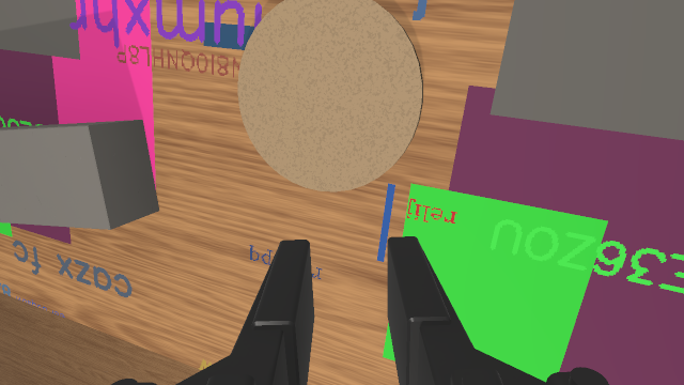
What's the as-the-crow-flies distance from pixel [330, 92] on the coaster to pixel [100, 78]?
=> 14.3 cm
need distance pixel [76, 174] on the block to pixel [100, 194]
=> 1.7 cm
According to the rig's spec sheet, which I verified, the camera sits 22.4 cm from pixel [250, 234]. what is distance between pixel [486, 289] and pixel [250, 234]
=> 12.6 cm
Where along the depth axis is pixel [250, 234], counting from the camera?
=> 22.4 cm
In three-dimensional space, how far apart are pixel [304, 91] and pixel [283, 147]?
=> 2.9 cm
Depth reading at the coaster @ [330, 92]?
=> 18.4 cm
